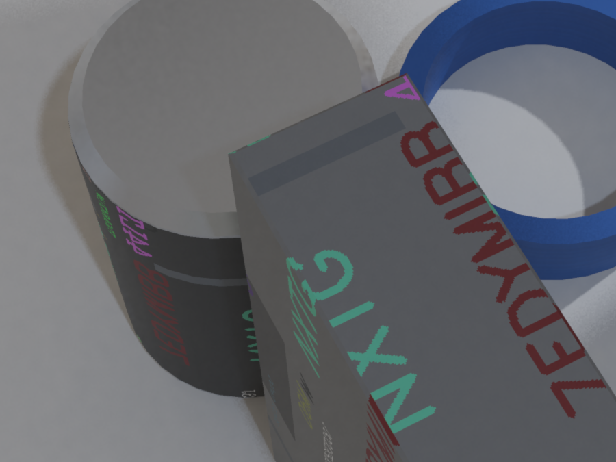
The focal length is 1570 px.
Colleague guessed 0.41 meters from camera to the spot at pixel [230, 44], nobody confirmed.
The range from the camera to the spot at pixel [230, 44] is 0.38 meters.
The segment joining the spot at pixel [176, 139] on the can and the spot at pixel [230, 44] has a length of 0.03 meters.
